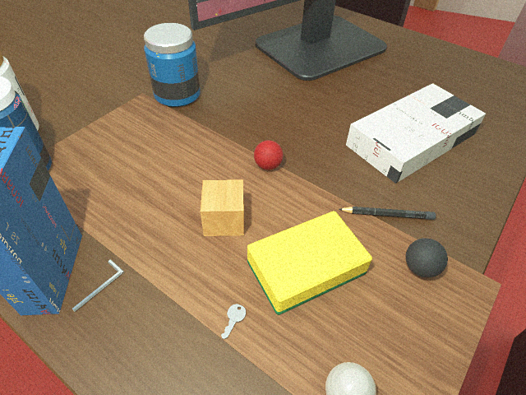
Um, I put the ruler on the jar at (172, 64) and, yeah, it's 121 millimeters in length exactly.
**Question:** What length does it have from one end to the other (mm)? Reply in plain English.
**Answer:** The longest visible dimension of the jar at (172, 64) is 121 millimeters.

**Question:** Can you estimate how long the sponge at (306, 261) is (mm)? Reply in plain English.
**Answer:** The longest visible dimension of the sponge at (306, 261) is 116 millimeters.

